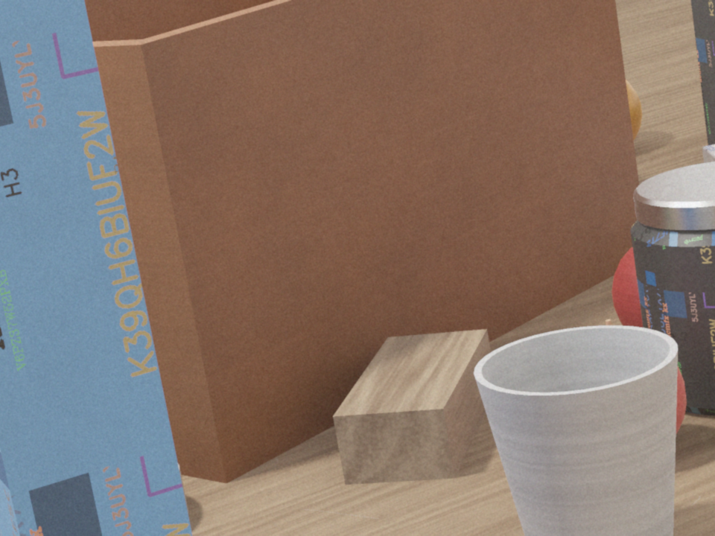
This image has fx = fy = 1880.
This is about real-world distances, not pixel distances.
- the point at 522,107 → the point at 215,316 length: 26 centimeters.
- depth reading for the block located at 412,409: 88 centimeters.
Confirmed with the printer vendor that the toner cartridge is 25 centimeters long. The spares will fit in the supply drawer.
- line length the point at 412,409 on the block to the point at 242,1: 46 centimeters.
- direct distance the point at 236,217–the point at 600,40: 32 centimeters.
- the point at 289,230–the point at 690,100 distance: 77 centimeters.
